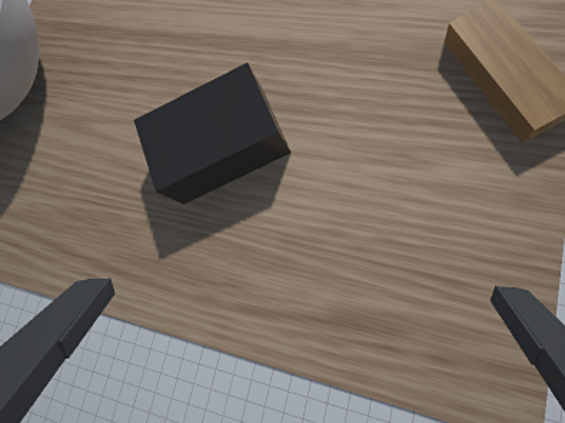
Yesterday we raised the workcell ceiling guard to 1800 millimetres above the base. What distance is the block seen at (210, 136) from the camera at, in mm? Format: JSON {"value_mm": 187}
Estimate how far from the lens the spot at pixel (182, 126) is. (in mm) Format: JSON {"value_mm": 194}
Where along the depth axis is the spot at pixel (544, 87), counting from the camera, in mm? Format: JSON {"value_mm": 159}
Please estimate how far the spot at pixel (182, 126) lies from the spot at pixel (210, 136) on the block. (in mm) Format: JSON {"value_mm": 18}
